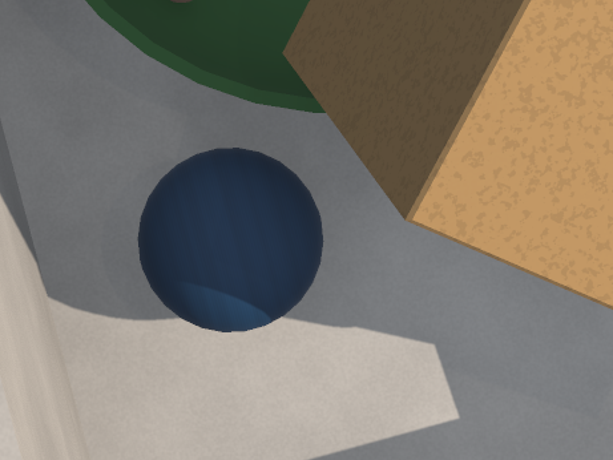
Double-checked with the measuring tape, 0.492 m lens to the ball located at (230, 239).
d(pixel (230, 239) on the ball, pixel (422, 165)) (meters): 0.087
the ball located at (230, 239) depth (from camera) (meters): 0.492
